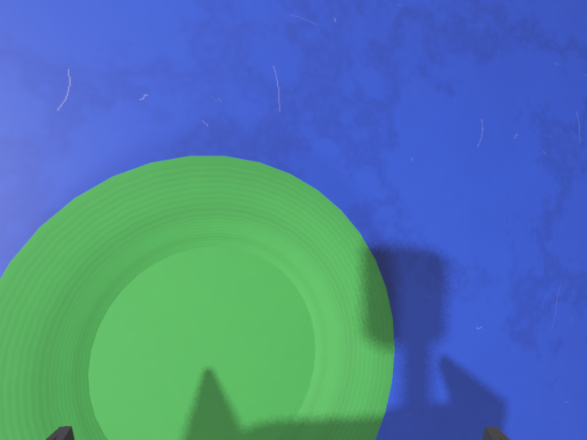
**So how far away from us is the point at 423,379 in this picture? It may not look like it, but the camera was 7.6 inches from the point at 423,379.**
That's 7.6 inches.

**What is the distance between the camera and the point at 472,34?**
It's 8.3 inches away.

